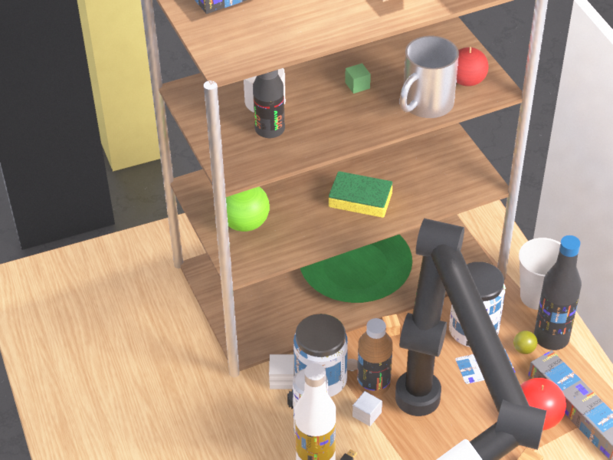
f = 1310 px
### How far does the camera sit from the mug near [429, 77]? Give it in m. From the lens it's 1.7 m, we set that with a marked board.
You said it's 1.7 m.

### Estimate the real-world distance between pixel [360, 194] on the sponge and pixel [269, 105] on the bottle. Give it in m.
Straight line: 0.25 m.

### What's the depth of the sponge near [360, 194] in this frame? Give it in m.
That's 1.88 m.

